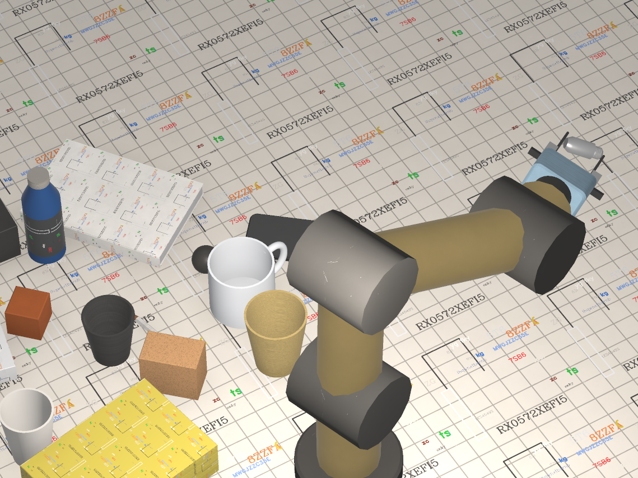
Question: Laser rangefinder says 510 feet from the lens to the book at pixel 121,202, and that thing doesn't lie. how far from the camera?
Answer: 510 feet can't be right. It looks like about 13.9 feet.

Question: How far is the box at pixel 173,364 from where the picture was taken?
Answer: ~13.1 feet

